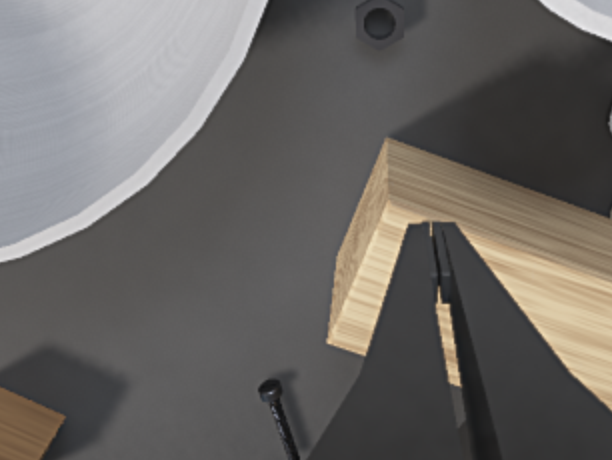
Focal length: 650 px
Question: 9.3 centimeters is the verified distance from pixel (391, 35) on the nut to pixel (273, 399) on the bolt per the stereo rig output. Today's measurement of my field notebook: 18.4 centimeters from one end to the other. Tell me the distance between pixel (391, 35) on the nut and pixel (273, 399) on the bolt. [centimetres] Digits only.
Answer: 9.3

